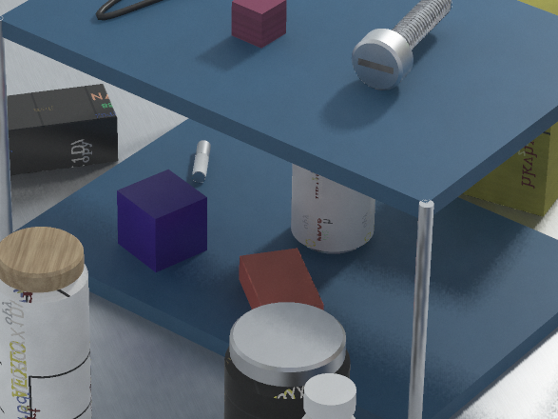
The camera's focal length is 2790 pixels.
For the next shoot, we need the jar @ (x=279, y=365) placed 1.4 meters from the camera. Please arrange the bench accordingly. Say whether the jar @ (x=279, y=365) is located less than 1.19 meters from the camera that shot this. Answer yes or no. no
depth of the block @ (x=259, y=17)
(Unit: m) 1.89 meters
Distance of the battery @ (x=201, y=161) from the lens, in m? 2.1 meters
